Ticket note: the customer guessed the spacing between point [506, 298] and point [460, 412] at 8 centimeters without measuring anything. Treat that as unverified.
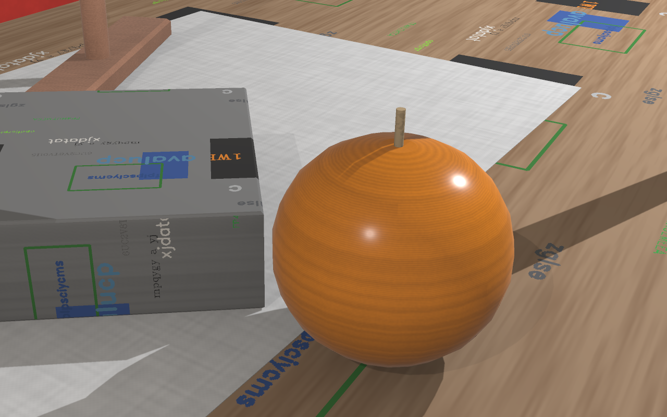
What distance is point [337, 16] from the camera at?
57.6 centimeters
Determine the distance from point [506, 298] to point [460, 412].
5.9 centimeters
